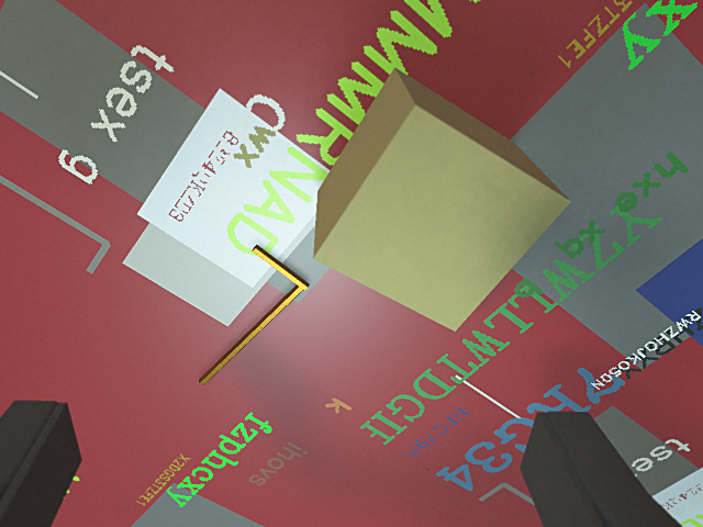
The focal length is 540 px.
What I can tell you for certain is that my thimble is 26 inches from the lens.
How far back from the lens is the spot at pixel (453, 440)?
about 8.9 inches

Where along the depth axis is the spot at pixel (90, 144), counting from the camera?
about 6.2 inches

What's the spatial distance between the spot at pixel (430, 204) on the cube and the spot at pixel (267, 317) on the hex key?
about 3.4 inches

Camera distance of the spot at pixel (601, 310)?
about 7.7 inches

